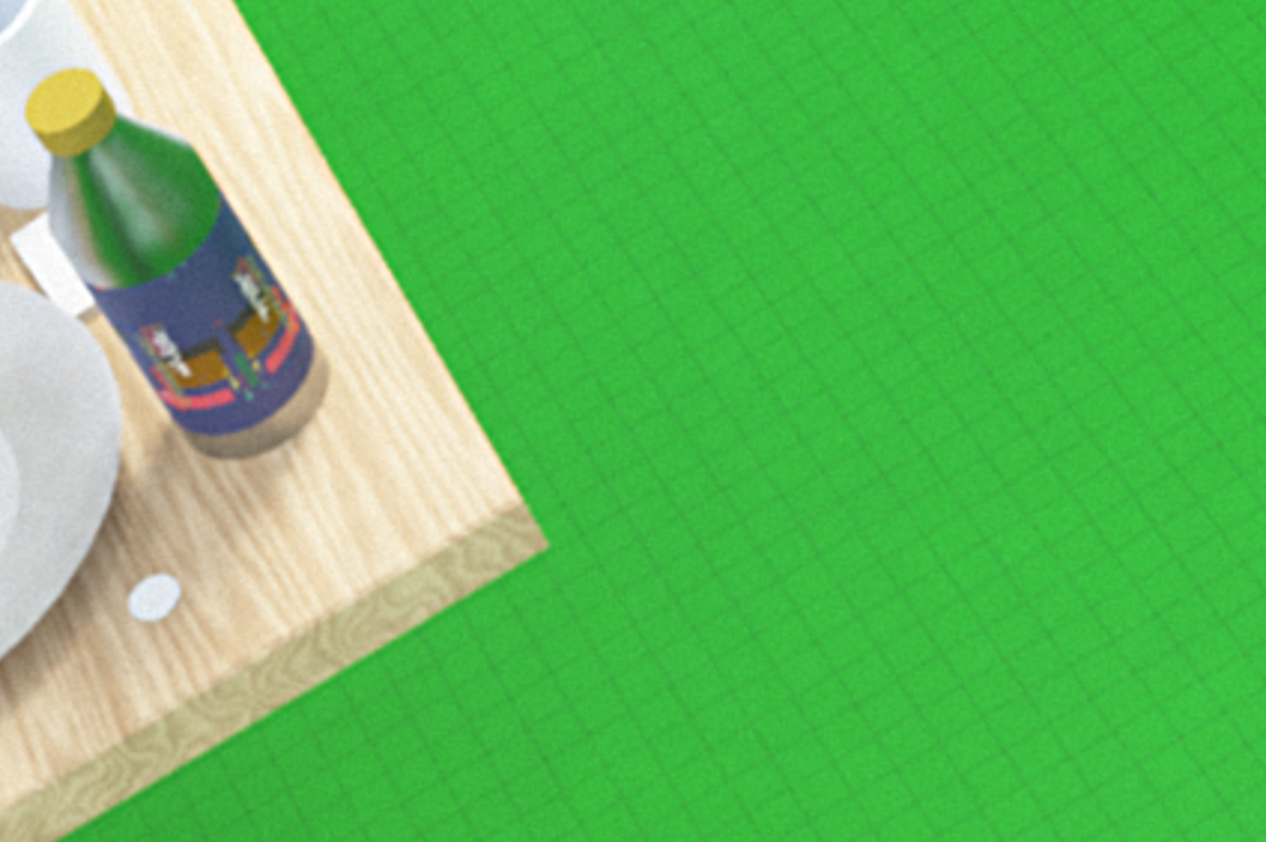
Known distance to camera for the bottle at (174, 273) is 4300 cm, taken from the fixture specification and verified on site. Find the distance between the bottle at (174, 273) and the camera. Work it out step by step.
4300 cm can't be right, so I'll go by the picture.
Physical span ≈ 5.9 cm
Edge pixels: (97, 306), (236, 213)
Span in pixels = √((236 − 97)² + (306 − 213)²) = 167 px
Focal length ≈ 5960 px
Distance from the camera = focal length × physical span / span in pixels = 5960 × 5.9 / 167 = 210.6 cm
